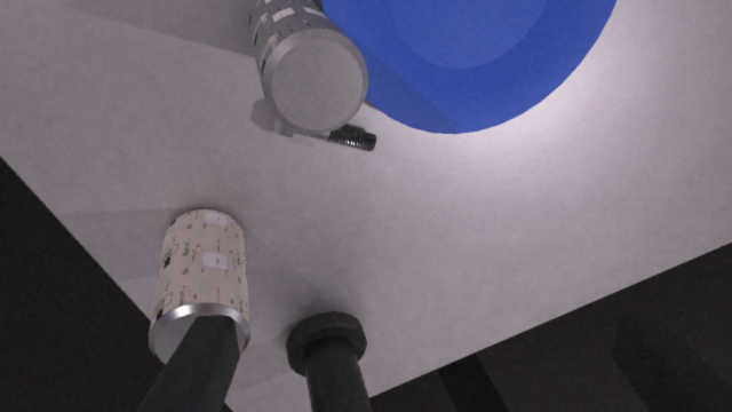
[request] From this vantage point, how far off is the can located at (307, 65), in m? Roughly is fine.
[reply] 0.21m
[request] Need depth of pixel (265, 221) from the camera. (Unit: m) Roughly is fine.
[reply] 0.41m
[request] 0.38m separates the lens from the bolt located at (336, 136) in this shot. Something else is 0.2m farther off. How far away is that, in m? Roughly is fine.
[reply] 0.58m
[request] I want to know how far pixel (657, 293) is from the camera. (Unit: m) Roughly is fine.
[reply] 2.48m
